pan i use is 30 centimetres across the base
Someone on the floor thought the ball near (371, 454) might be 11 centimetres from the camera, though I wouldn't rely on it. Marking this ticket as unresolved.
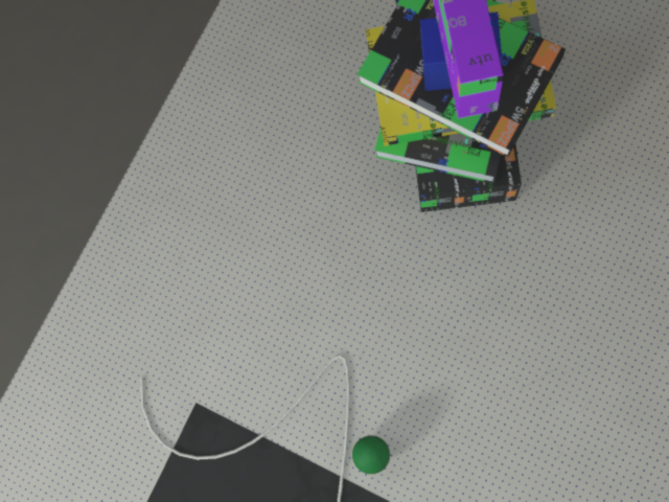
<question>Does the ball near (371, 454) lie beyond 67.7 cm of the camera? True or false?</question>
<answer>True</answer>
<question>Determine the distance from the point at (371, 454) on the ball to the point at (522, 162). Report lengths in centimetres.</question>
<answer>38.4</answer>
